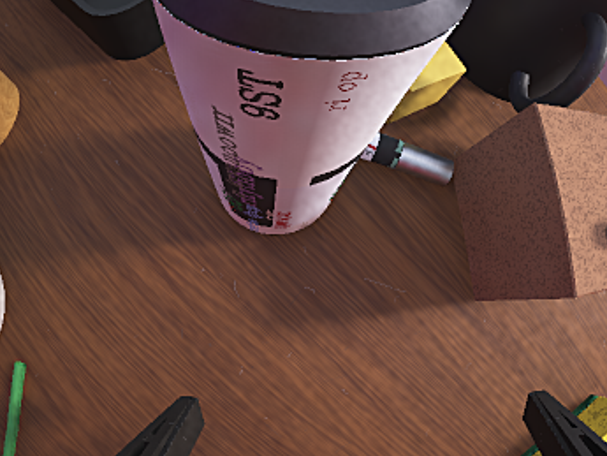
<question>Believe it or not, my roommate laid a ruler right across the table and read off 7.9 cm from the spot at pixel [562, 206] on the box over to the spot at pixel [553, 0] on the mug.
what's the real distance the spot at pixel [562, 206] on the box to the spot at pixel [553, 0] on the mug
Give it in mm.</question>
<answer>79 mm</answer>
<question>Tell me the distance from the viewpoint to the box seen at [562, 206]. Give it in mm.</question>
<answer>93 mm</answer>
